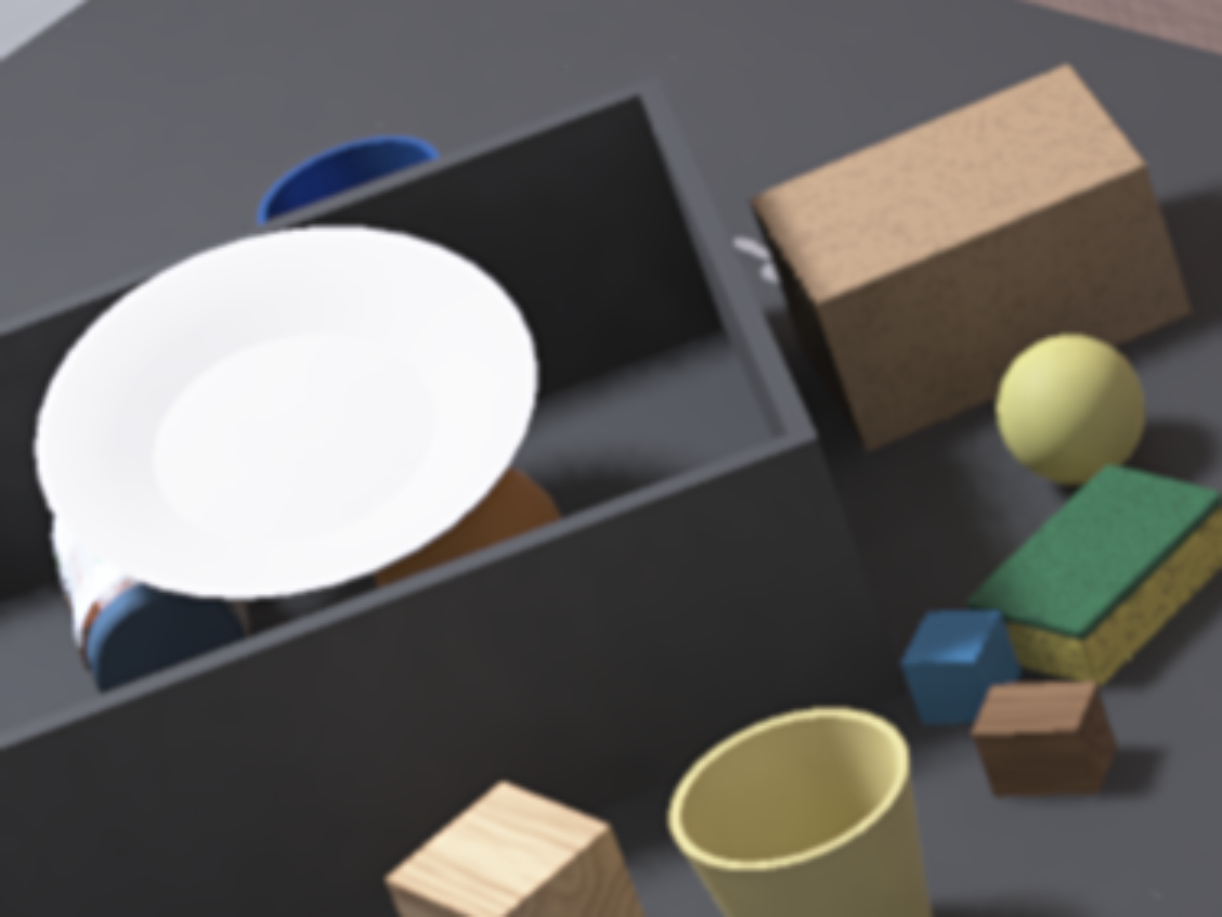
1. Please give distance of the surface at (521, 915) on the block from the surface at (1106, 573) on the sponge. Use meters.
0.27 m
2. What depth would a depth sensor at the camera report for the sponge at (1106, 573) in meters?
2.36 m
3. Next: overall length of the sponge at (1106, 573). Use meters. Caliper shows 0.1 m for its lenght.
0.1 m
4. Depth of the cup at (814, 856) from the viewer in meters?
2.28 m
